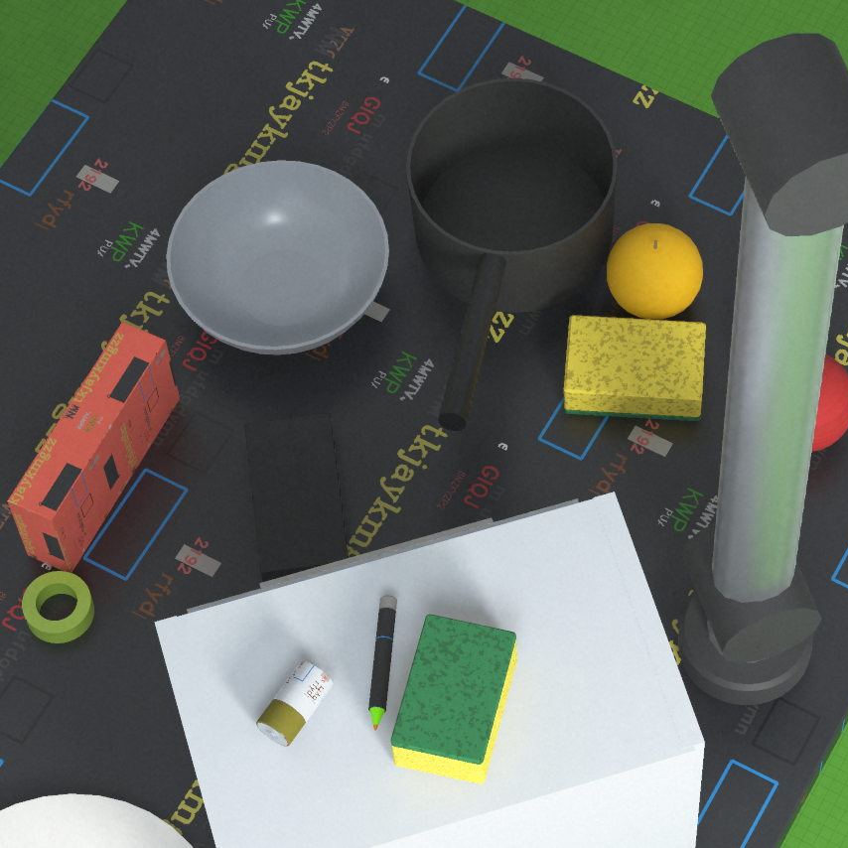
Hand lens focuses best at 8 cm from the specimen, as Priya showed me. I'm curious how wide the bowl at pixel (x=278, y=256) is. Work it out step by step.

Depth ≈ 243.3 cm
Endpoints: (167, 257), (387, 257)
Size in pixels = 387 - 167 = 220 px
Focal length ≈ 3000 px
Actual size = depth * size in pixels / focal length = 243.3 * 220 / 3000 = 17.8 cm
